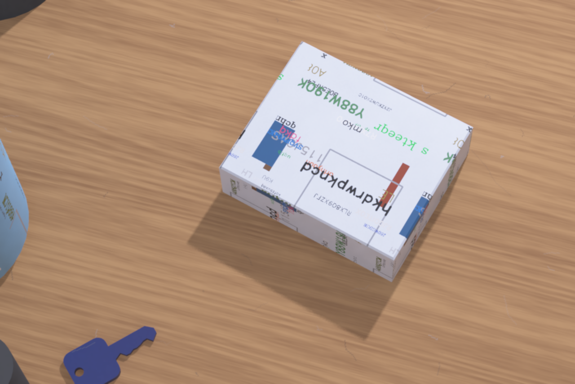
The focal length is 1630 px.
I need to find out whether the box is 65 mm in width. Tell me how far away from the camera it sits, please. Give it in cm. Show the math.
Real span ≈ 8.8 cm
Opposite edges: (256, 110), (436, 206)
Apparent span = √((436 − 256)² + (206 − 110)²) = 204 px
Depth = focal length × real span / apparent span = 1630 × 8.8 / 204 = 70.3 cm
